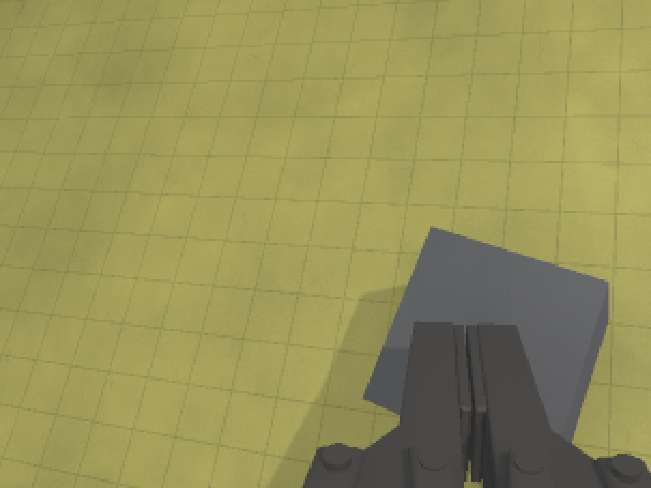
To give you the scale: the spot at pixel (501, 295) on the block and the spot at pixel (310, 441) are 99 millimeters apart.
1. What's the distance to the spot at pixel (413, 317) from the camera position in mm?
About 178 mm.
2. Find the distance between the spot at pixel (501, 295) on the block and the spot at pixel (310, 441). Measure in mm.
99 mm.
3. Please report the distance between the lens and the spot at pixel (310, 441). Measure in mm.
About 234 mm.
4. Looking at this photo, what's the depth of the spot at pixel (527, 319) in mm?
About 165 mm.
